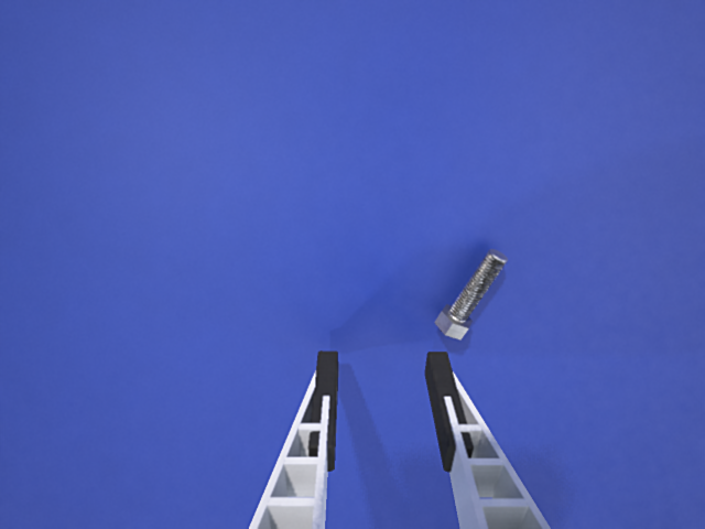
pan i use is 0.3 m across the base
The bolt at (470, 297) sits 0.12 m from the camera.
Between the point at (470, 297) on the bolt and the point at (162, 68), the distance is 0.1 m.
